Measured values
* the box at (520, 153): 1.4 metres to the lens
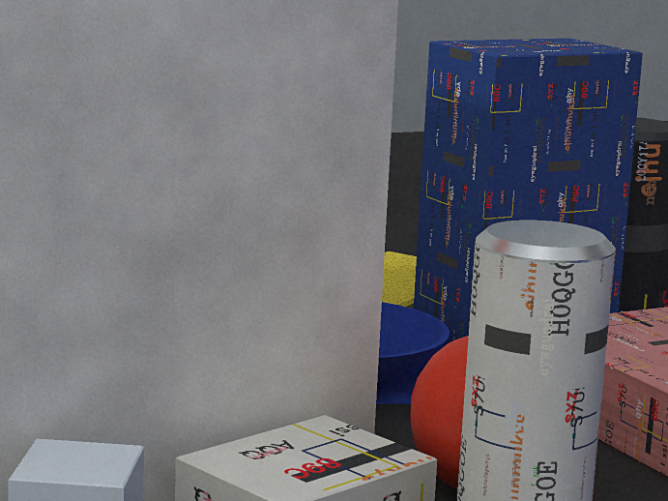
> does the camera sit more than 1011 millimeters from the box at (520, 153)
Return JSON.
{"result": true}
